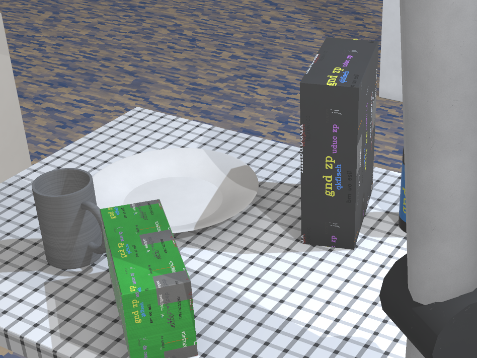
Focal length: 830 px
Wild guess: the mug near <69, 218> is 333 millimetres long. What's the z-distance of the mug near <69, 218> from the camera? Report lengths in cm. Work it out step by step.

Actual size ≈ 11.9 cm
Opposite edges: (59, 168), (79, 267)
Size in the image = √((79 - 59)² + (267 - 168)²) = 101 px
Depth = focal length · actual size / size in the image = 830 · 11.9 / 101 = 97.8 cm
